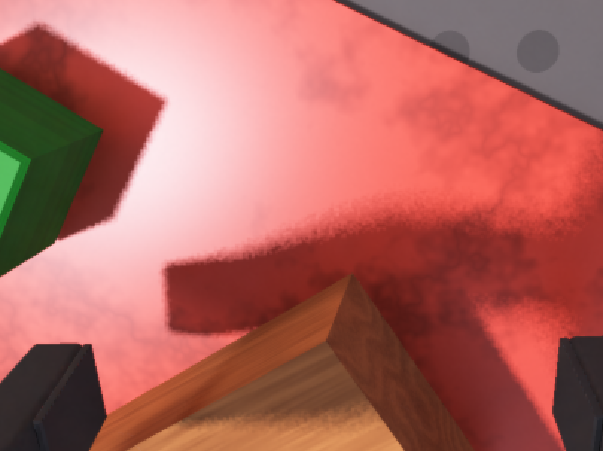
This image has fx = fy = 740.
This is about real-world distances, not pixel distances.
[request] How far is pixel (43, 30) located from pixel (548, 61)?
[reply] roughly 0.096 m
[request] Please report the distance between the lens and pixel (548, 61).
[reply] 0.132 m.
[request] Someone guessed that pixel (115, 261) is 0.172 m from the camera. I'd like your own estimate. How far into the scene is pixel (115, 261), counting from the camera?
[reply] Approximately 0.161 m.
